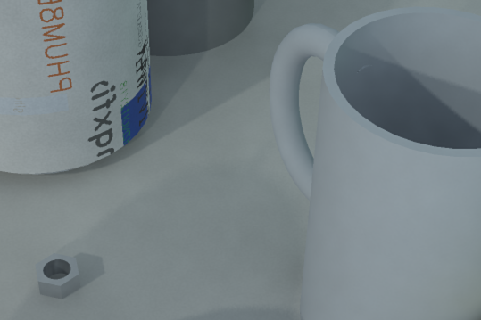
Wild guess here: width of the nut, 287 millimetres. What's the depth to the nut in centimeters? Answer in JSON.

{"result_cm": 34.3}

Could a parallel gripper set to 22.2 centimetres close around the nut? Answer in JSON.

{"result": true}

